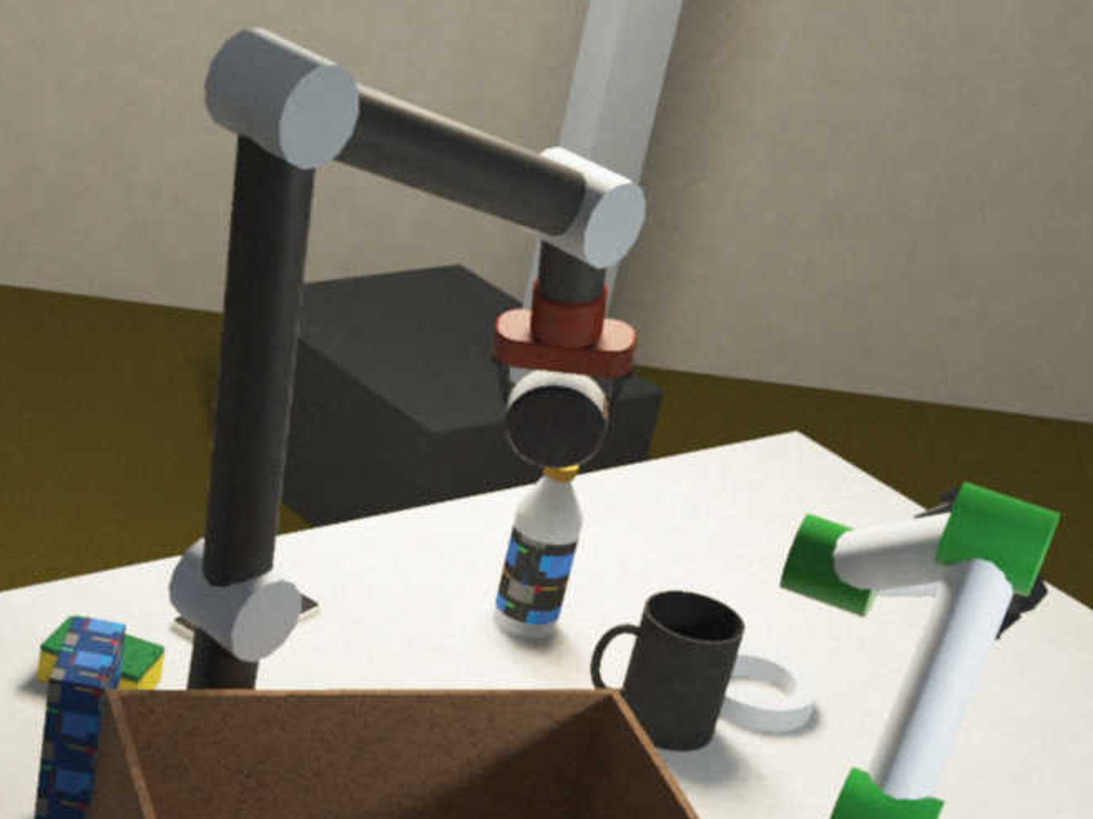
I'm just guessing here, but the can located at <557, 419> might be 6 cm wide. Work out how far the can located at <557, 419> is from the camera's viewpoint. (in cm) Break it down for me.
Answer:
True size ≈ 8.2 cm
Opposite edges: (507, 415), (604, 426)
Size in the image = √((604 − 507)² + (426 − 415)²) = 98 px
Focal length ≈ 2180 px
Depth = focal length × true size ÷ size in the image = 2180 × 8.2 ÷ 98 = 182.4 cm
